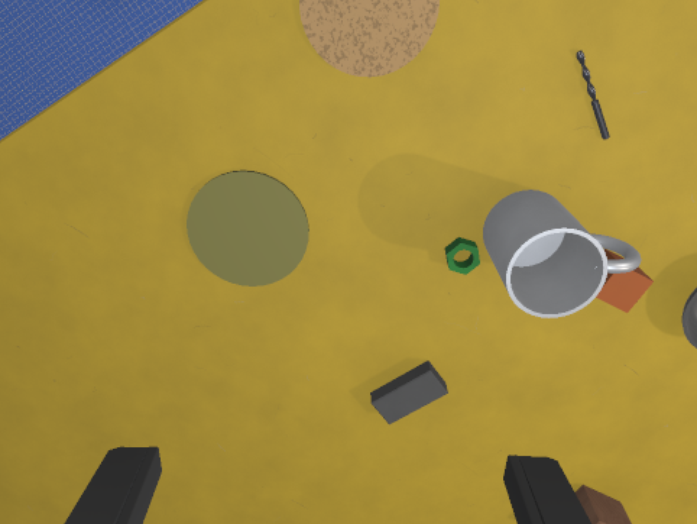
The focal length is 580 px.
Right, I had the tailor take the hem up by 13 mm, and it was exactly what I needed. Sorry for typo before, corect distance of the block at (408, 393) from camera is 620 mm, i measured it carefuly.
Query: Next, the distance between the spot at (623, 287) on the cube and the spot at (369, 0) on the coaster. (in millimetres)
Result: 343
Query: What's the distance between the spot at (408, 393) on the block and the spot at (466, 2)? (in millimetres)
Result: 379
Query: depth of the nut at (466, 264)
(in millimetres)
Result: 571
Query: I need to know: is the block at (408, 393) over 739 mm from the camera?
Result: no
